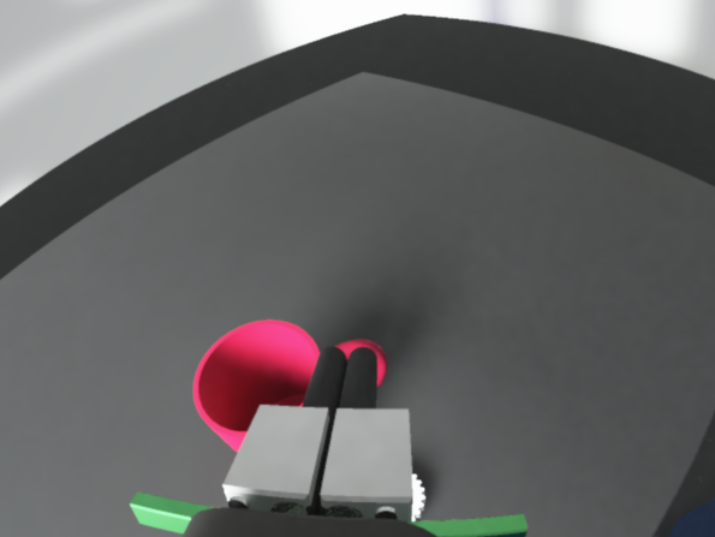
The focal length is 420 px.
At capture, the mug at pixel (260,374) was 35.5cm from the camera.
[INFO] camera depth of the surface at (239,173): 74.6cm
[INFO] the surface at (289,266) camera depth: 53.6cm
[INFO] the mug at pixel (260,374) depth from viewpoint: 35.5cm
